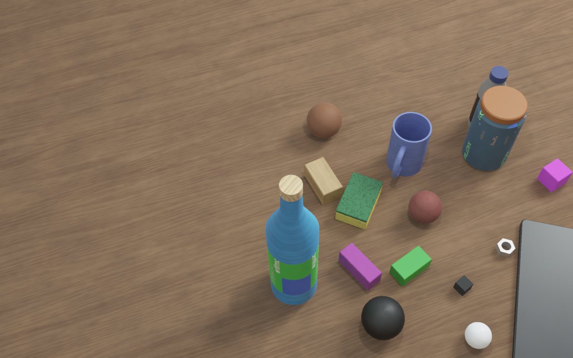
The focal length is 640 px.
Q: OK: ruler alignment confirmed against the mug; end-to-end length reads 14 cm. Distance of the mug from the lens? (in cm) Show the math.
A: Actual size ≈ 14.0 cm (as stated)
Endpoints: (403, 176), (415, 112)
Size in the image = √((415 − 403)² + (176 − 112)²) = 65 px
Depth = focal length × actual size / size in the image = 640 × 14.0 / 65 = 137.8 cm
